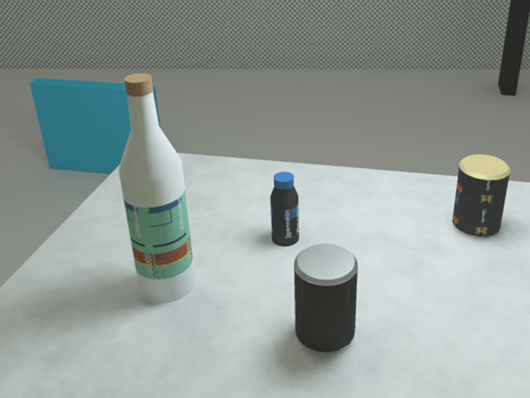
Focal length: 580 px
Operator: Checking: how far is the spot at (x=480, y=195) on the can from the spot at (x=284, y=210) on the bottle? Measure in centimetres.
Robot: approx. 28.8 cm
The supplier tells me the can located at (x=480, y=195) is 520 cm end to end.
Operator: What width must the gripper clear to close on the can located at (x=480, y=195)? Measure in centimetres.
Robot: approx. 7.2 cm
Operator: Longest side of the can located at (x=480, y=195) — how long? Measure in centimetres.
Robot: I think there's been a mix-up: it looks like 12.6 cm, not 520 cm.
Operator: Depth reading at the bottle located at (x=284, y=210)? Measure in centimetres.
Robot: approx. 84.7 cm
